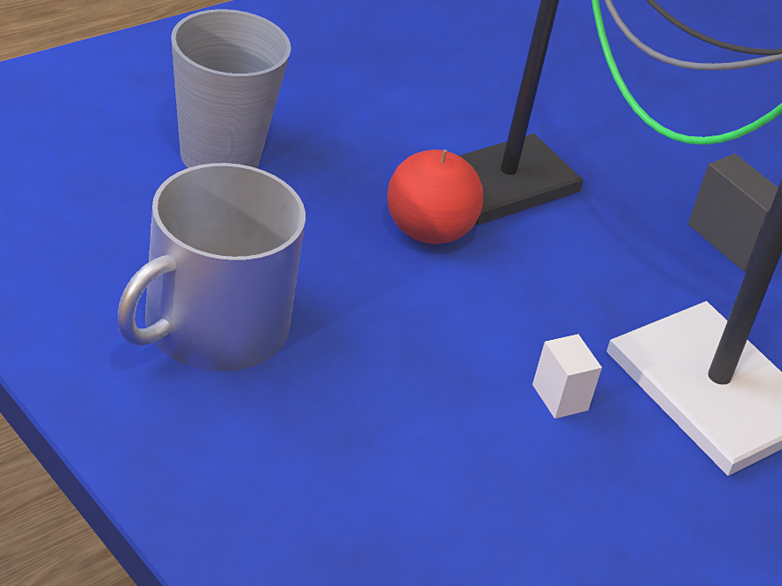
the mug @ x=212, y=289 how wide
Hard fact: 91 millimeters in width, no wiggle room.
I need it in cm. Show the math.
Actual size ≈ 9.1 cm (as stated)
Answer: 9.1 cm
